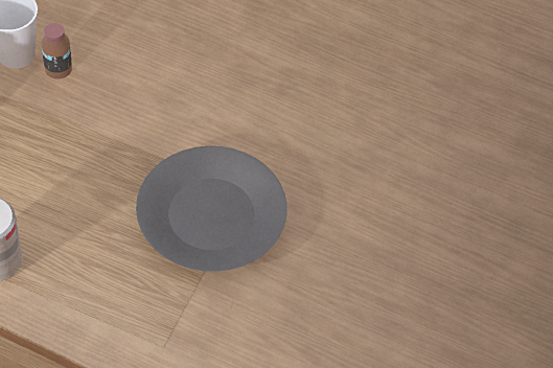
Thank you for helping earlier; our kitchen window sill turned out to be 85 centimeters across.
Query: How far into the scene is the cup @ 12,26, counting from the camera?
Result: About 223 centimeters
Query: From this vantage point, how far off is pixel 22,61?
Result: About 221 centimeters
